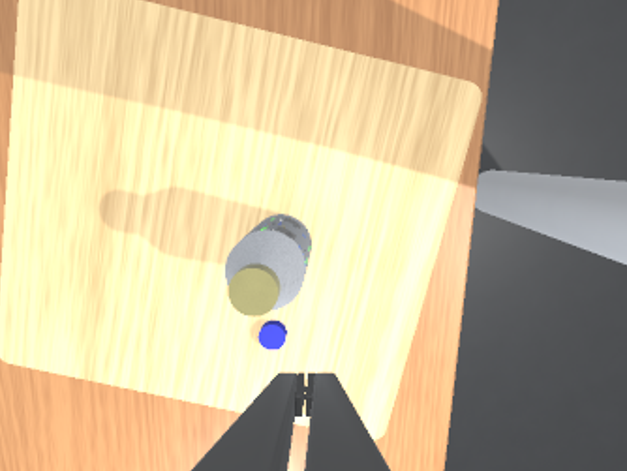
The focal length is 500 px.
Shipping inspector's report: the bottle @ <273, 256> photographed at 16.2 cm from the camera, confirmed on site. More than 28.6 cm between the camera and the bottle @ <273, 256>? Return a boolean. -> False
